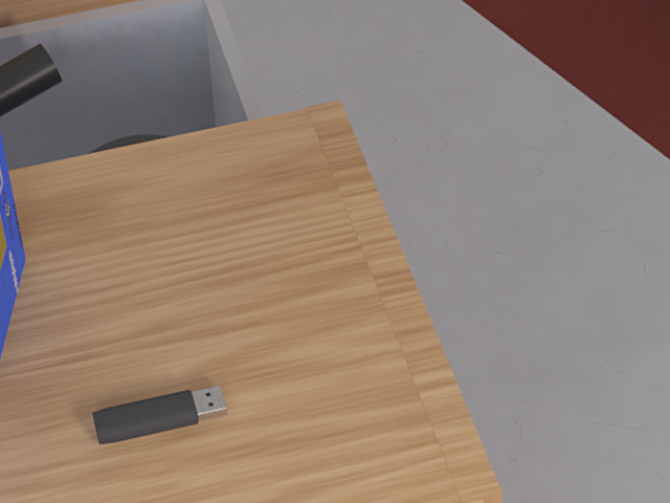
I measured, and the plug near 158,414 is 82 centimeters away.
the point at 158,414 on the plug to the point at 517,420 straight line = 49 centimeters
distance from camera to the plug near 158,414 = 82 centimeters
